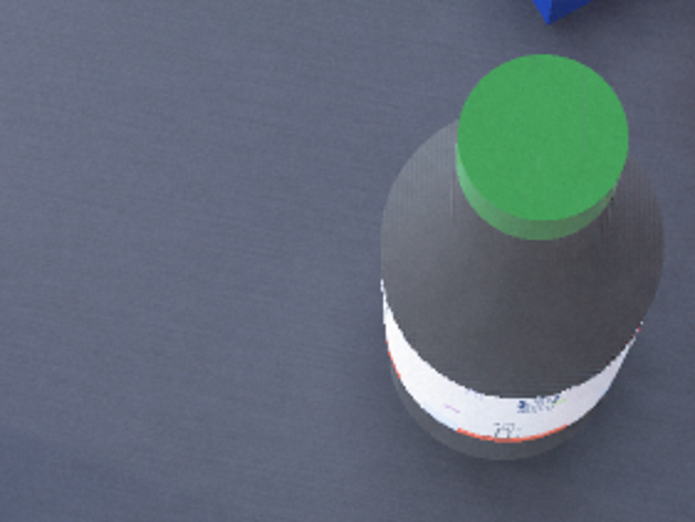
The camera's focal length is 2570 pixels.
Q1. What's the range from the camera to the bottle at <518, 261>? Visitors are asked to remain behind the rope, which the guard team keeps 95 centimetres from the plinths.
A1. 48.4 centimetres

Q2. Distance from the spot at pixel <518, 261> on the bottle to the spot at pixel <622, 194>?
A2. 3.8 centimetres

